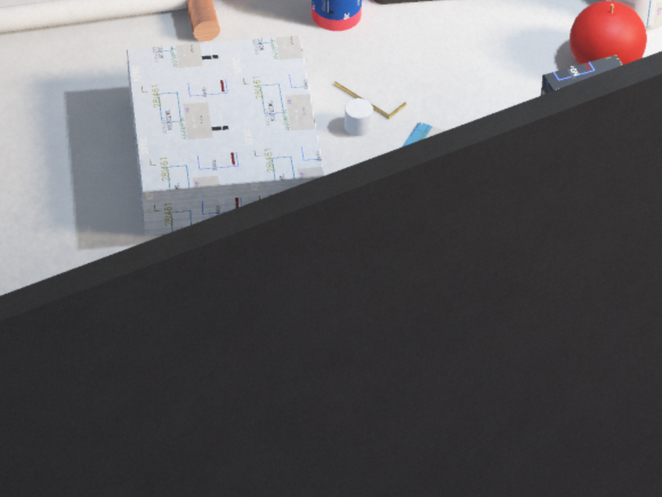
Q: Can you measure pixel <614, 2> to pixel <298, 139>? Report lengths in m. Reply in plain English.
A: Pixel <614, 2> and pixel <298, 139> are 0.36 m apart.
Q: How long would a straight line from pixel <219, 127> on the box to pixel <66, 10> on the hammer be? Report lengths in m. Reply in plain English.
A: Straight-line distance, pixel <219, 127> on the box to pixel <66, 10> on the hammer: 0.26 m.
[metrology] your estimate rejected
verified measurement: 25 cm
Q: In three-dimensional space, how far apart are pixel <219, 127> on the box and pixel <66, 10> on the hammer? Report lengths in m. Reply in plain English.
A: Pixel <219, 127> on the box and pixel <66, 10> on the hammer are 0.25 m apart.
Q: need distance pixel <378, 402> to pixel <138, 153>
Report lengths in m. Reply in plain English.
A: The straight-line distance between pixel <378, 402> and pixel <138, 153> is 0.51 m.
